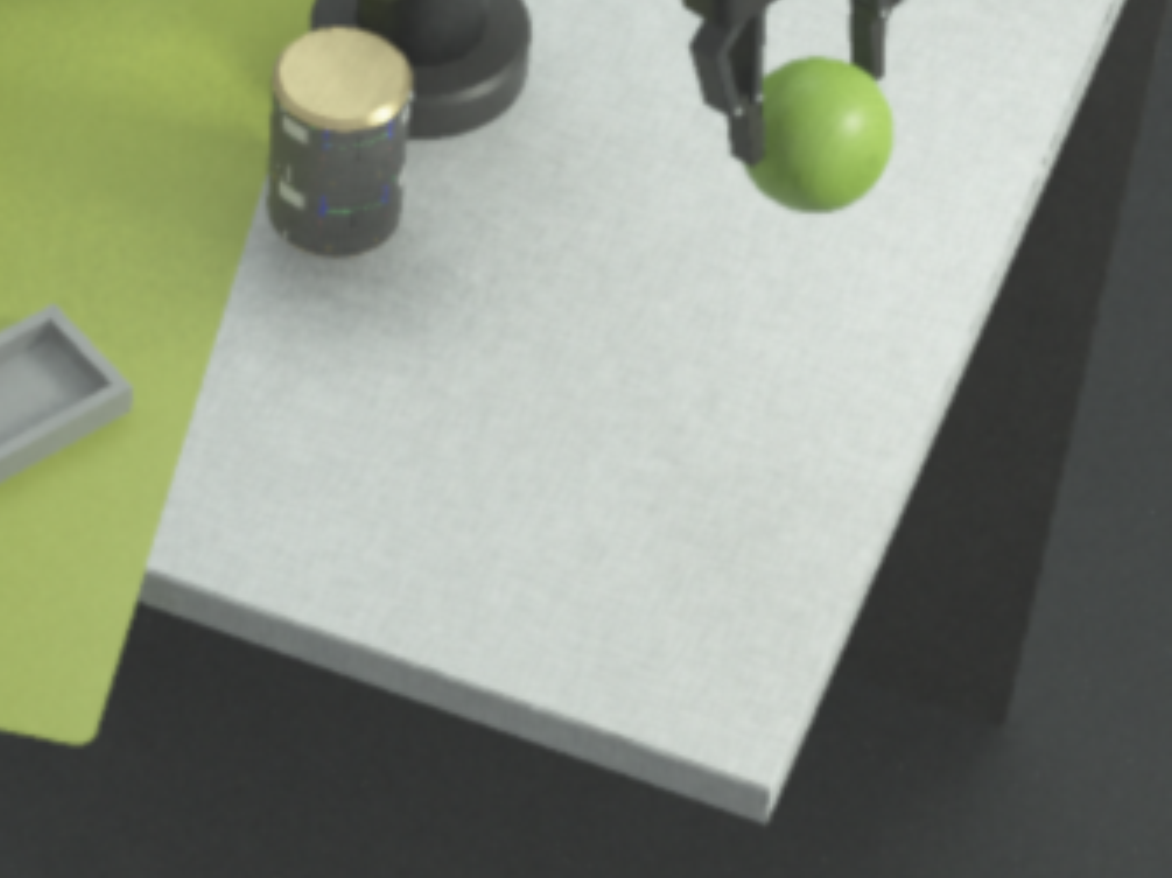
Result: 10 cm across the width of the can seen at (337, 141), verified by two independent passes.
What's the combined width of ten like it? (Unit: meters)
1
